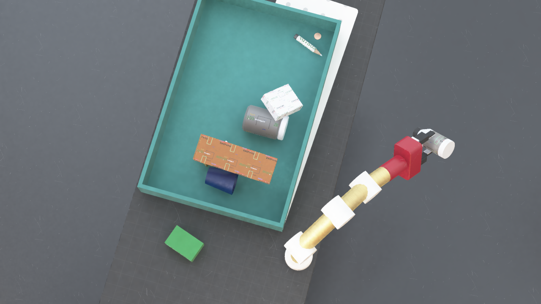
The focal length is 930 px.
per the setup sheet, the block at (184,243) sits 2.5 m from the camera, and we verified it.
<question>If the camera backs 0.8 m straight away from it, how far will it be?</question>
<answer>3.3 m.</answer>
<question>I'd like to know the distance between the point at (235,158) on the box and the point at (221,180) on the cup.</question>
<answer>0.1 m.</answer>
